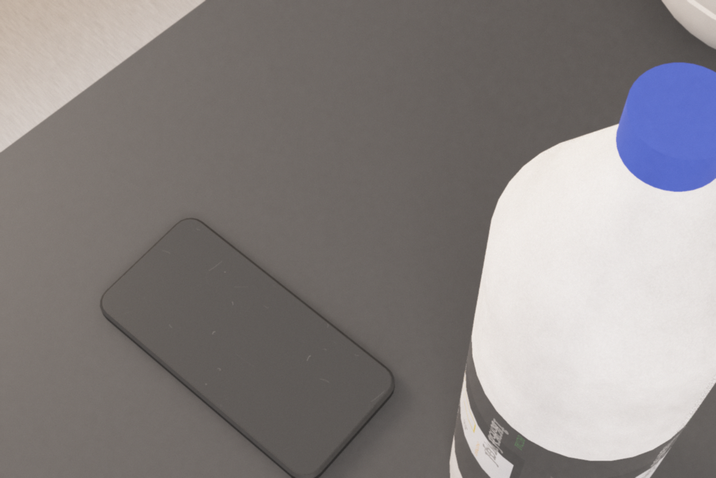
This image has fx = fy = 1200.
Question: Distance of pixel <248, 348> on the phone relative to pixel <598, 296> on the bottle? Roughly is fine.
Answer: Looks like 29 centimetres.

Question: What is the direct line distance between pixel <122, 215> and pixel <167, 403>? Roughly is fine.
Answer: I get 11 centimetres.

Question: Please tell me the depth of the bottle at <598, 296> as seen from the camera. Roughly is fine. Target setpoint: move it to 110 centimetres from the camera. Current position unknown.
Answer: Looks like 34 centimetres.

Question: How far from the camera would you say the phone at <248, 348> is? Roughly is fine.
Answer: 61 centimetres, roughly.

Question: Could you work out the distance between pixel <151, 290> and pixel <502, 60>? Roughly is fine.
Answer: Roughly 24 centimetres in a straight line.

